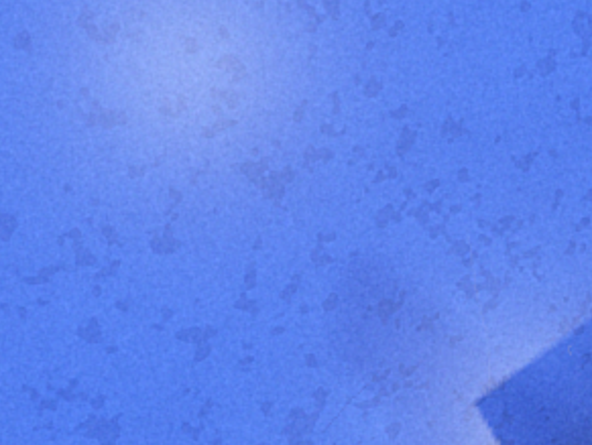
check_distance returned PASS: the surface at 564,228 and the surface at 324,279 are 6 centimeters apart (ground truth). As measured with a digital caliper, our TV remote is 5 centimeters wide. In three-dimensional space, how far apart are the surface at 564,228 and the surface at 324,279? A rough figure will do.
6 centimeters.
